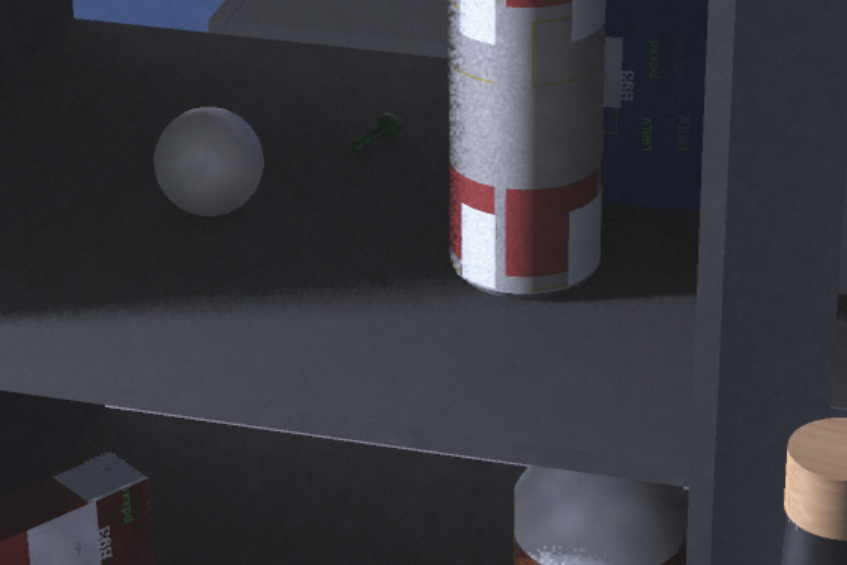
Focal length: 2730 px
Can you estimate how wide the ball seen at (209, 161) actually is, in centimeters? 3.8
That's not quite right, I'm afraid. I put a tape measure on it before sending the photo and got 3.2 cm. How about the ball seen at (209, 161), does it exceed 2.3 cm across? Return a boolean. True
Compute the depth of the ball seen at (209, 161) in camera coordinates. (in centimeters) 81.5
